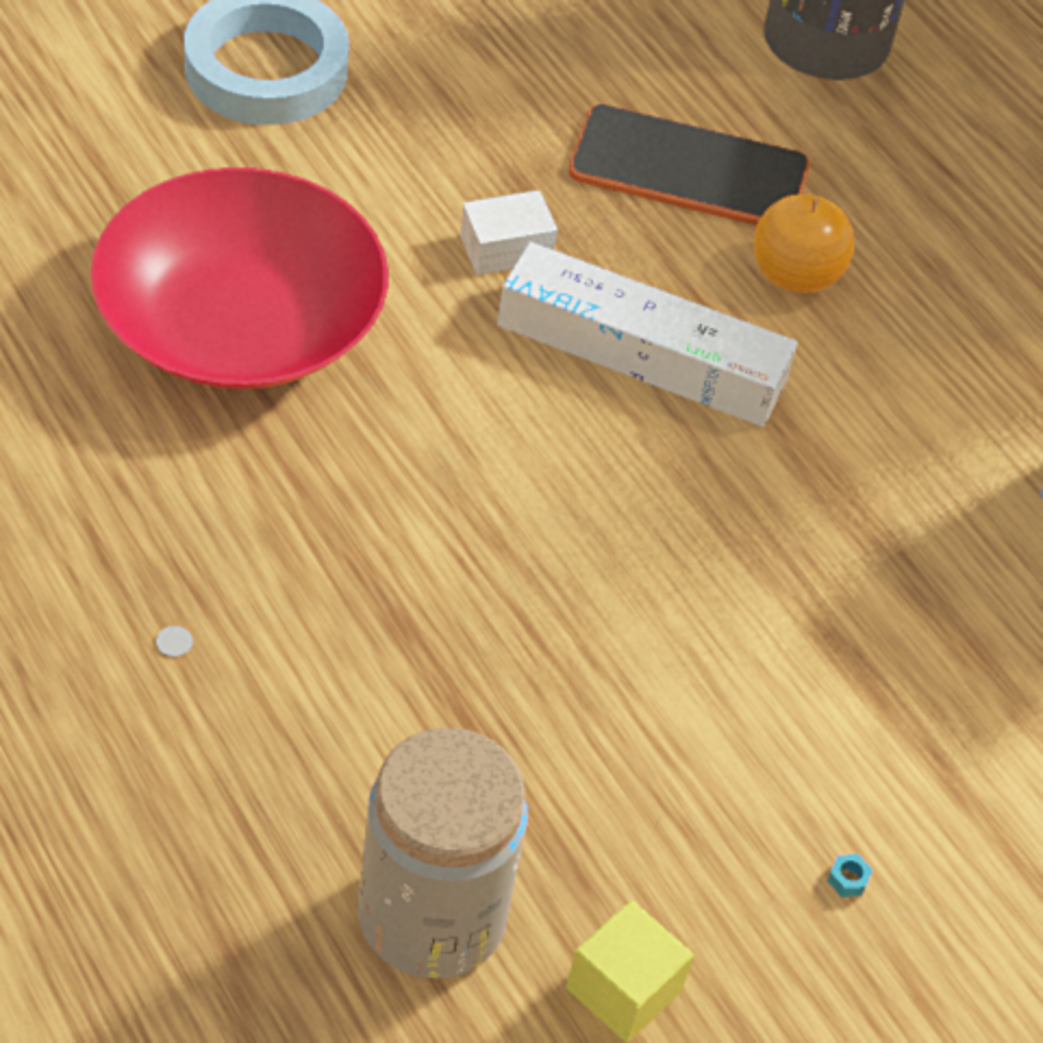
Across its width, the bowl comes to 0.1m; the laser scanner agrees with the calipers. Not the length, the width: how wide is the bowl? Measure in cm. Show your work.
Physical size = 10.0 cm (from the question)
Answer: 10.0 cm
